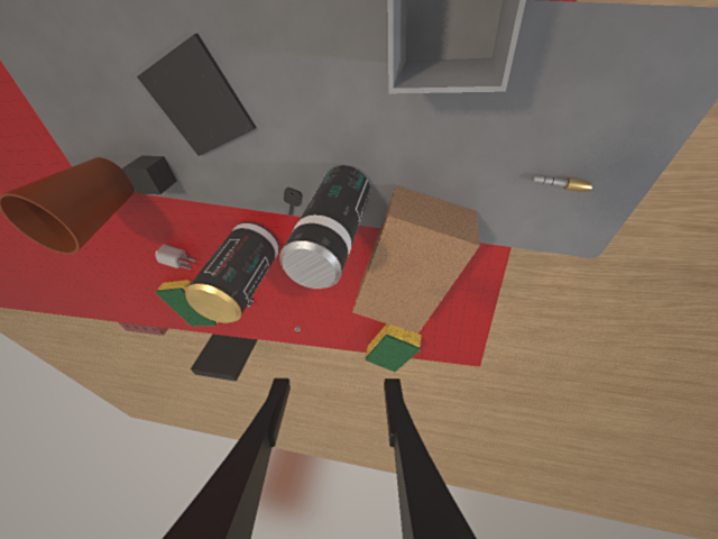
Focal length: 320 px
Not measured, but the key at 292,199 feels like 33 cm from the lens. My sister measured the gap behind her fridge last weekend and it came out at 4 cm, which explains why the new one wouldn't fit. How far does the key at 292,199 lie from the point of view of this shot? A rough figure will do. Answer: 38 cm
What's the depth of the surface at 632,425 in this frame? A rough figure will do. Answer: 202 cm
